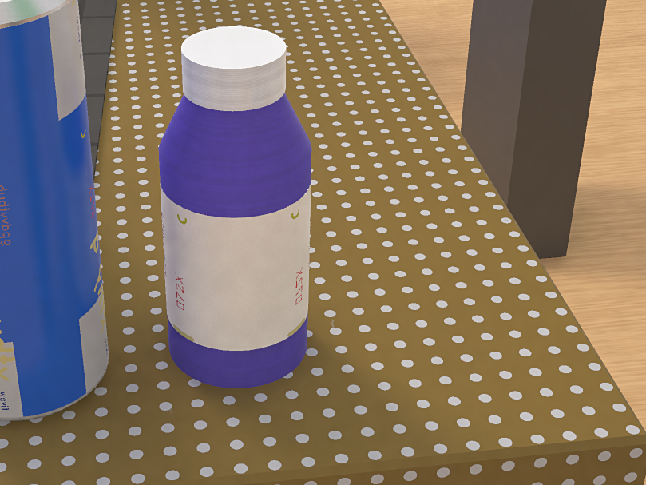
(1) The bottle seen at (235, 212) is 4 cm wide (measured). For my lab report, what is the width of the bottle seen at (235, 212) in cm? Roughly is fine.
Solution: 4
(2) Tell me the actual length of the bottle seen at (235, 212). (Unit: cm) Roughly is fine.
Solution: 10
